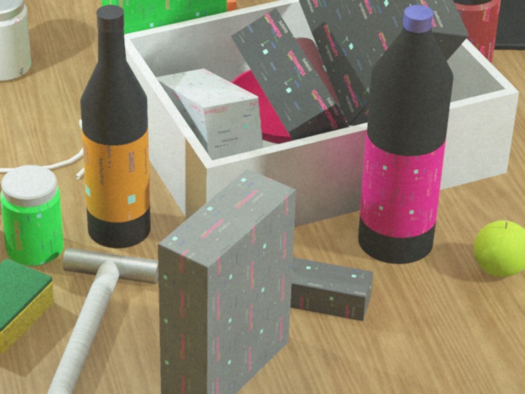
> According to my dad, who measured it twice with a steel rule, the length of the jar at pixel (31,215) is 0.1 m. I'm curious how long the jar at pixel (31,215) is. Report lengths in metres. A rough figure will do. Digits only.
0.1
